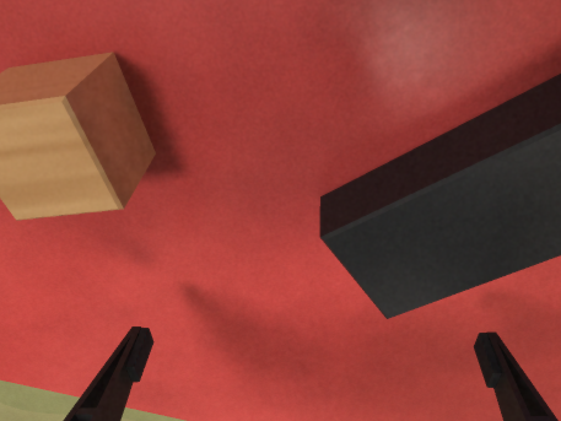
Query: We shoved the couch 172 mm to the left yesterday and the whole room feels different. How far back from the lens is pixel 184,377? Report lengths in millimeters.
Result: 185 mm.
